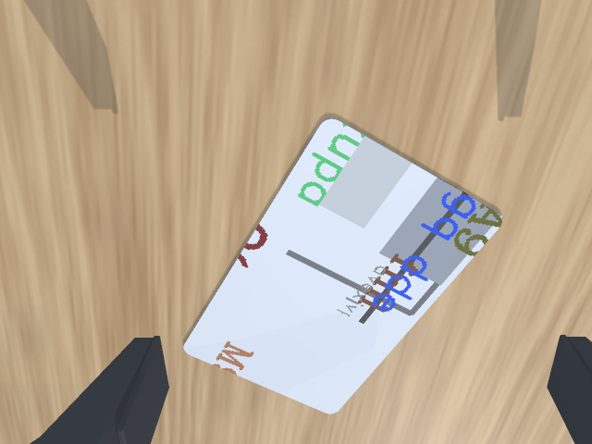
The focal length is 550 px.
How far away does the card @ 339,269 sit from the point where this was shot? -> 149 millimetres
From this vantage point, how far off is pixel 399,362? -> 166 millimetres
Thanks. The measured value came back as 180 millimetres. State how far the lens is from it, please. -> 180 millimetres
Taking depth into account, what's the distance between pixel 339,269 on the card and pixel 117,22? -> 88 millimetres
